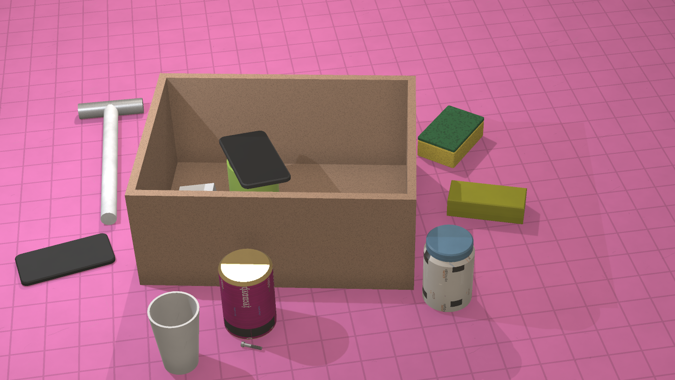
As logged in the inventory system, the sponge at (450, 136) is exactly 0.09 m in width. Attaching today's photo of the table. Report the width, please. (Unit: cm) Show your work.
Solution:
True size ≈ 9.0 cm (from the question)
Answer: 9.0 cm
